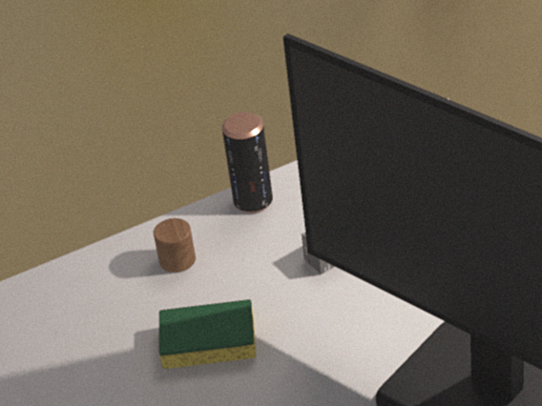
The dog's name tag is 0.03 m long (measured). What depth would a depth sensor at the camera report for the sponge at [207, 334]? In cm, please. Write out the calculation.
Real size ≈ 11.2 cm
Endpoints: (159, 339), (254, 328)
Size in the image = √((254 − 159)² + (339 − 328)²) = 96 px
Focal length ≈ 1490 px
Depth = focal length × real size / size in the image = 1490 × 11.2 / 96 = 173.8 cm
